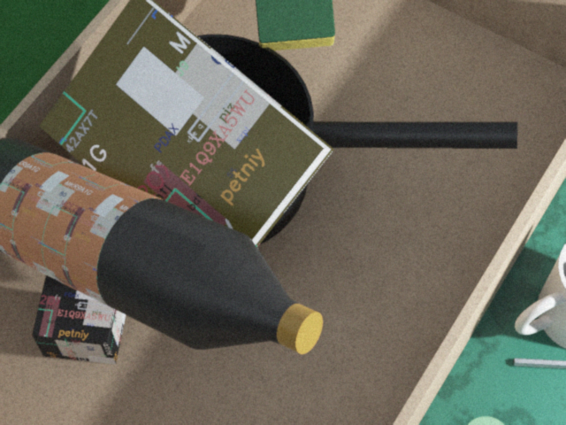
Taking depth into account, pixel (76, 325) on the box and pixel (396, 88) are 38.1 centimetres apart.
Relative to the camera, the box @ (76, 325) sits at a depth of 90.8 centimetres.
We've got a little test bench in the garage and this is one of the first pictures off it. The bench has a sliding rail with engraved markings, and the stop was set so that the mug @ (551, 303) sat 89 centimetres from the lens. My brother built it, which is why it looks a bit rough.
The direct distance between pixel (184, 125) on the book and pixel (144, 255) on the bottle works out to 13.1 centimetres.
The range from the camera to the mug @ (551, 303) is 89 centimetres.
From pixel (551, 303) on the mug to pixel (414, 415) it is 15.4 centimetres.
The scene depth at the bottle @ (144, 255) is 77.7 centimetres.
